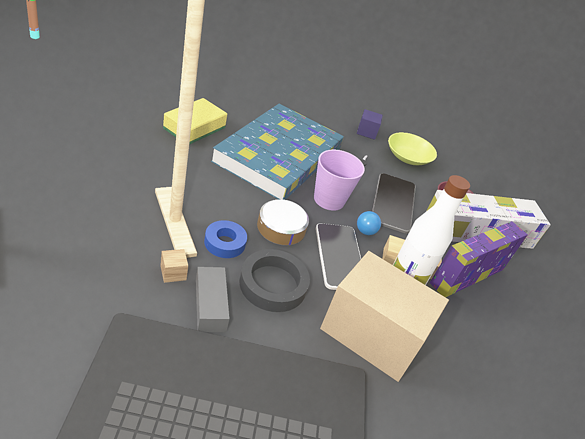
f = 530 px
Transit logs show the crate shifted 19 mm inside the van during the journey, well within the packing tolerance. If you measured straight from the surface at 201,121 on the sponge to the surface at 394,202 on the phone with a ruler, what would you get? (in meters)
0.409
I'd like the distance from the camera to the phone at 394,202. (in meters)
1.04
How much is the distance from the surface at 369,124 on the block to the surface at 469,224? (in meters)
0.342
